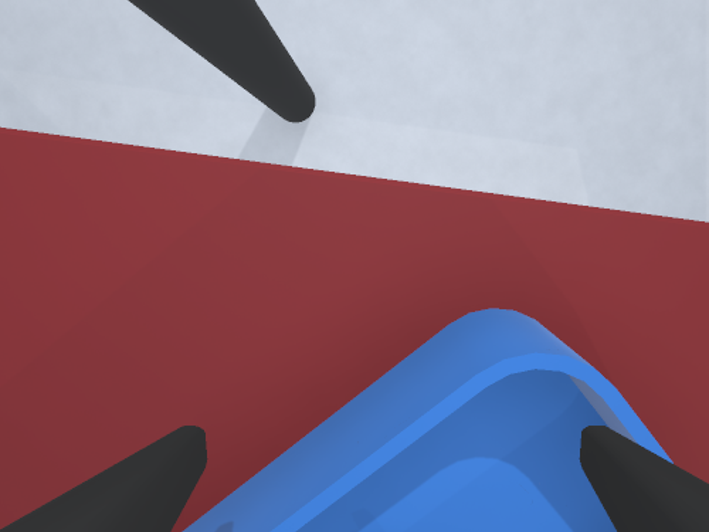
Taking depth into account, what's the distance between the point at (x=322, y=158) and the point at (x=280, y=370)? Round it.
92 cm

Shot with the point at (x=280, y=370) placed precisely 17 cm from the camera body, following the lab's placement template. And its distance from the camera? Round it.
17 cm

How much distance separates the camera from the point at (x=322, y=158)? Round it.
101 cm

